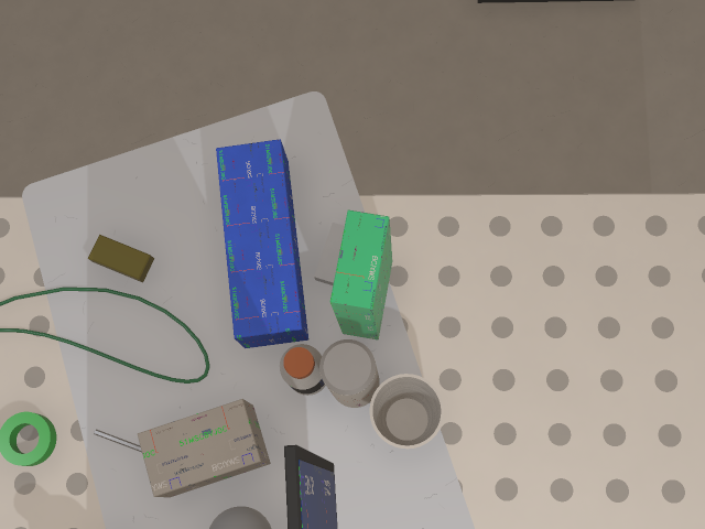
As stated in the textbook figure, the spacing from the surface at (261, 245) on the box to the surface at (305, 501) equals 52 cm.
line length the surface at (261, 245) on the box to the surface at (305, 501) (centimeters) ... 52
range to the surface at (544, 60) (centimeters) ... 261.6
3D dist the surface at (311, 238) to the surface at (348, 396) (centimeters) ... 28.9
